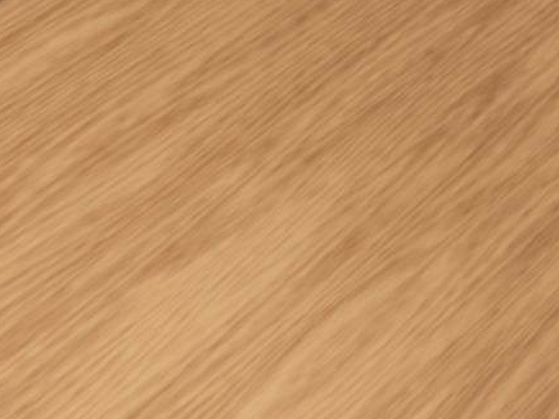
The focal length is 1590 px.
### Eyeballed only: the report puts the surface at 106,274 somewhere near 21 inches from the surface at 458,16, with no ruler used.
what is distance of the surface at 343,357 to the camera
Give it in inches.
42 inches.

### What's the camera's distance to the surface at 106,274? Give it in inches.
42 inches.

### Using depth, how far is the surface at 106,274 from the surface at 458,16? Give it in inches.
16 inches.

